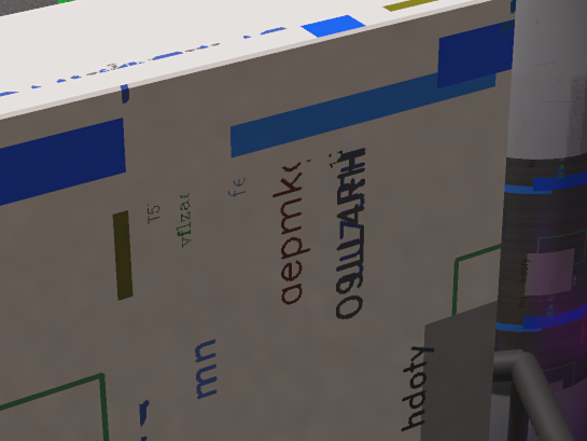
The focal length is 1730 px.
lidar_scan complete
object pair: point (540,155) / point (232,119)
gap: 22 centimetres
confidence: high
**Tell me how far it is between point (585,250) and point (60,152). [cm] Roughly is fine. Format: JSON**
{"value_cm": 28}

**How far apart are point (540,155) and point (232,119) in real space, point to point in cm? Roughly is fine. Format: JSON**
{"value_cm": 22}

